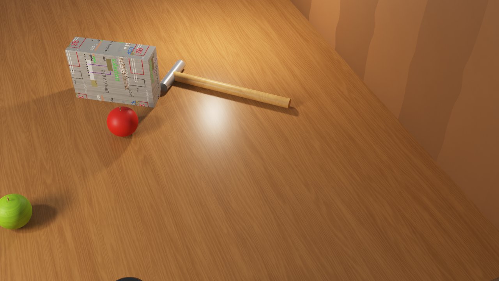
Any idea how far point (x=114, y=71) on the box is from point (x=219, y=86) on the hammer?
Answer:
27 cm
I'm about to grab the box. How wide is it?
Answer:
16 cm
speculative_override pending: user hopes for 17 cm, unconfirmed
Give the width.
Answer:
16 cm
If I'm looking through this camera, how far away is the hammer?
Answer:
148 cm
